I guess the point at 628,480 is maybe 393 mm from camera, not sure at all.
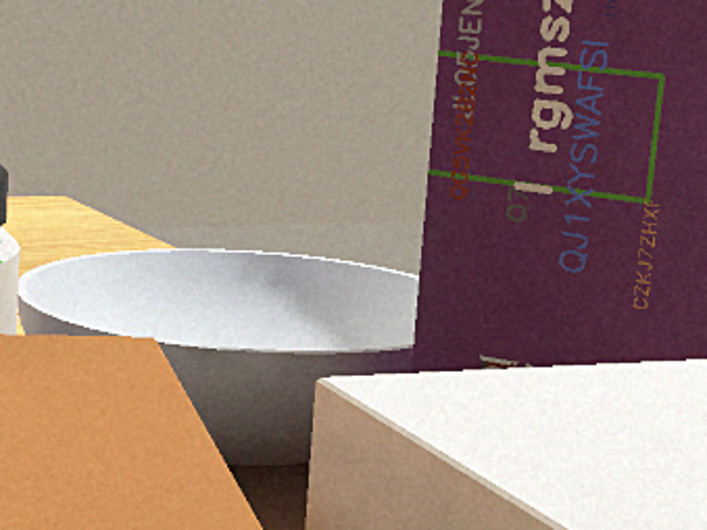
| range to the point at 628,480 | 303 mm |
